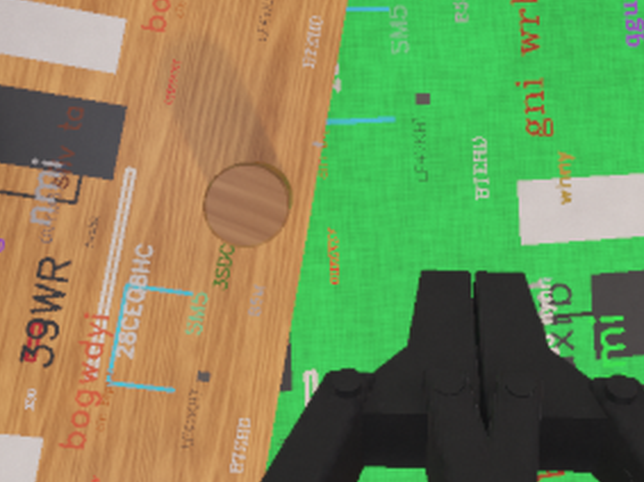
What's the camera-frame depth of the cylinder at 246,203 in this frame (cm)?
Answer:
30.5
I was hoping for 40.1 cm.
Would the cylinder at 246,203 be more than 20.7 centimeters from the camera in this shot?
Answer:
yes
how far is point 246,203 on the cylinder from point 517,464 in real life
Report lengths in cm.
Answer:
21.9
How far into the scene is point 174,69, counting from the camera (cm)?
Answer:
35.5
